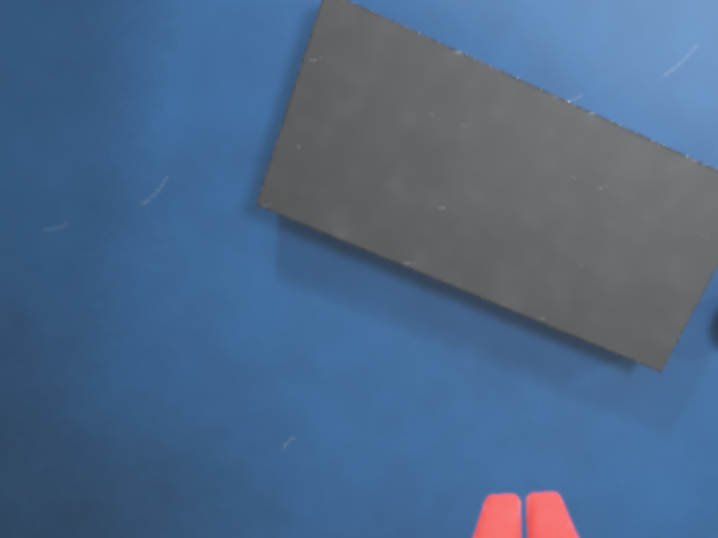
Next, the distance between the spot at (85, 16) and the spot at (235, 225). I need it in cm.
About 12.4 centimetres
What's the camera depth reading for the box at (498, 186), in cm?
About 37.6 centimetres
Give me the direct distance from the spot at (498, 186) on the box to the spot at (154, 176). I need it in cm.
About 19.1 centimetres
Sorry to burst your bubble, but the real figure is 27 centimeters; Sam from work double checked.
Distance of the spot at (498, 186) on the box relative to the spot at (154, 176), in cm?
27 centimetres
